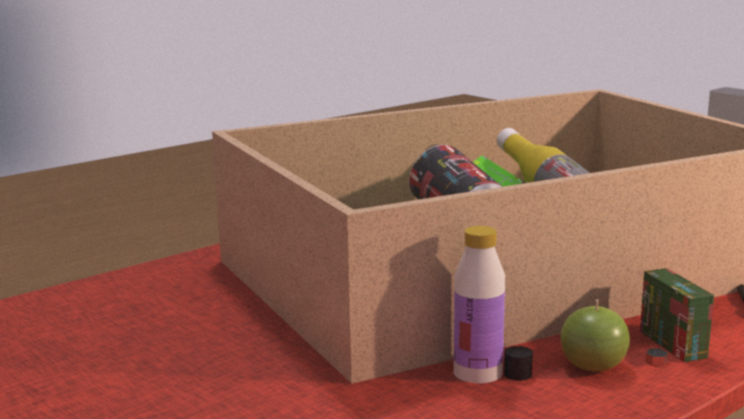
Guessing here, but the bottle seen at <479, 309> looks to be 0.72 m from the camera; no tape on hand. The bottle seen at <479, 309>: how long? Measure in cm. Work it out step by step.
Depth: about 97.4 cm
Edge pixels: (477, 382), (481, 226)
Span in pixels = sqrt((481 - 477)^2 + (382 - 226)^2) = 156 px
Focal length: about 1030 px
Actual span = depth * span in pixels / focal length = 97.4 * 156 / 1030 = 14.8 cm
